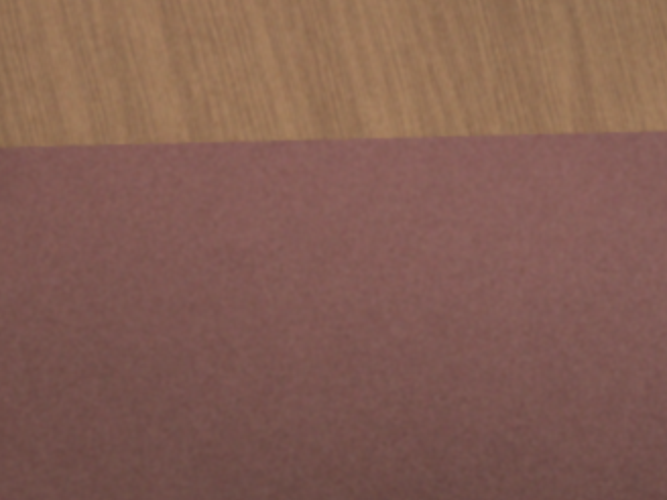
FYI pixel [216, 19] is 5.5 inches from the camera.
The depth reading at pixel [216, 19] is 5.5 inches.
